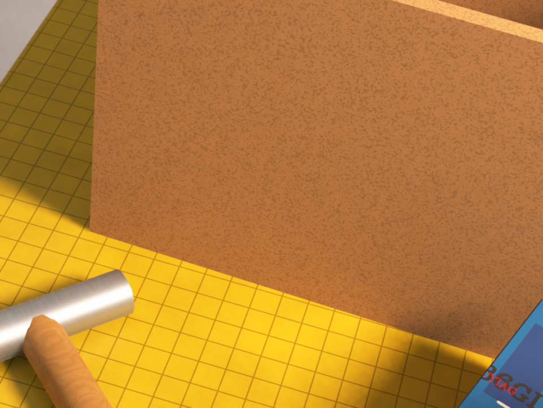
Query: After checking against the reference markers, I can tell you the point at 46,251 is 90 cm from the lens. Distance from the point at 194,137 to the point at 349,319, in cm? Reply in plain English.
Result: Straight line: 17cm.
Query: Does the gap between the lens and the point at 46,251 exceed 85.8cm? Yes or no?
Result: yes
